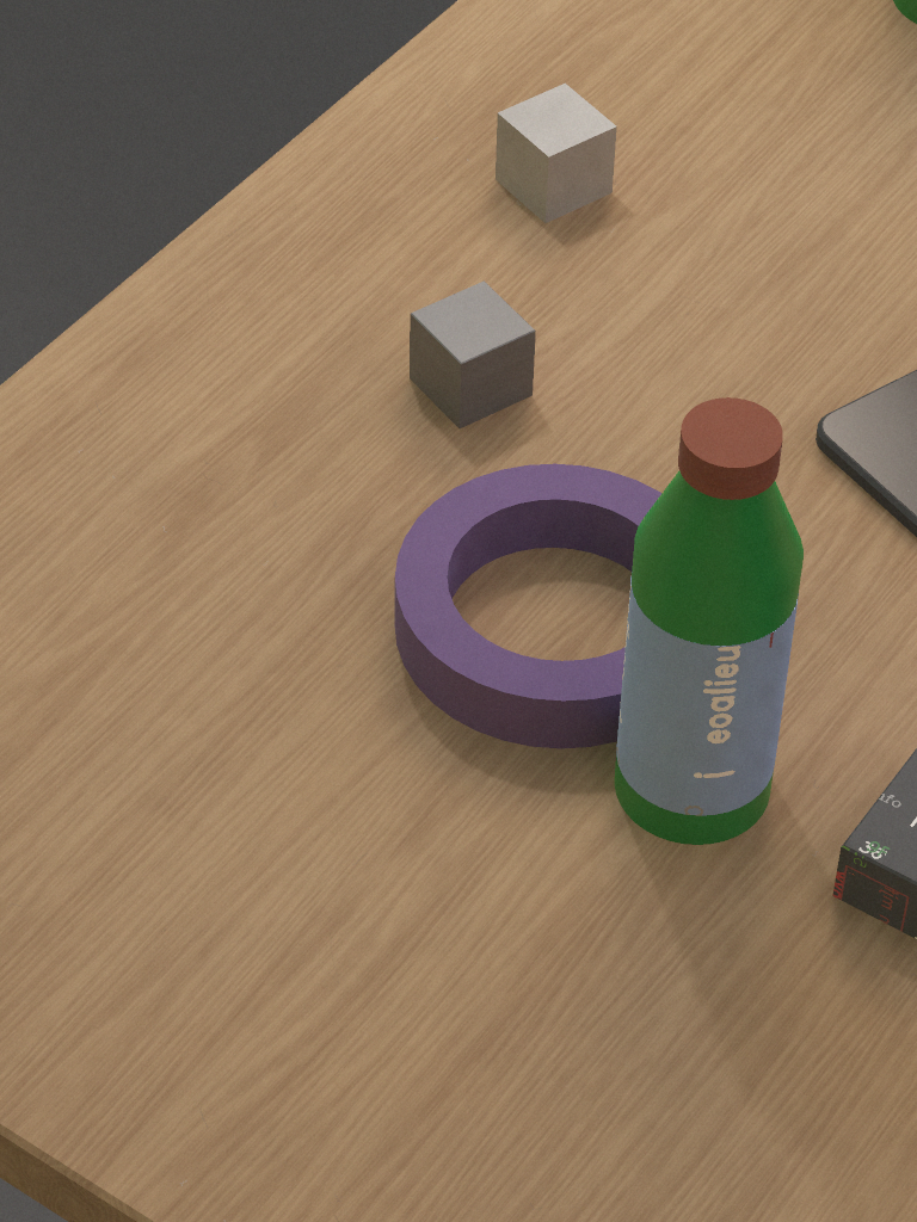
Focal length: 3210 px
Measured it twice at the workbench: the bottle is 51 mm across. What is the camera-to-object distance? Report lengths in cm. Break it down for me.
Physical size = 5.1 cm, as given
Endpoints: (629, 610), (793, 632)
Apparent size = √((793 − 629)² + (632 − 610)²) = 165 px
Depth = focal length × physical size / apparent size = 3210 × 5.1 / 165 = 99.2 cm
